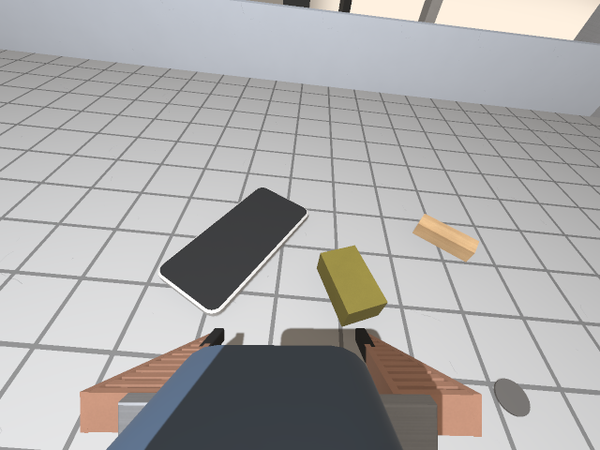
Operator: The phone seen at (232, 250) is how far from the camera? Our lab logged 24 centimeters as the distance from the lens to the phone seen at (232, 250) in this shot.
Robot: 24 centimeters
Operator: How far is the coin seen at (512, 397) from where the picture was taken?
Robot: around 18.5 centimeters
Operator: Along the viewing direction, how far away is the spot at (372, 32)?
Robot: around 50.4 centimeters
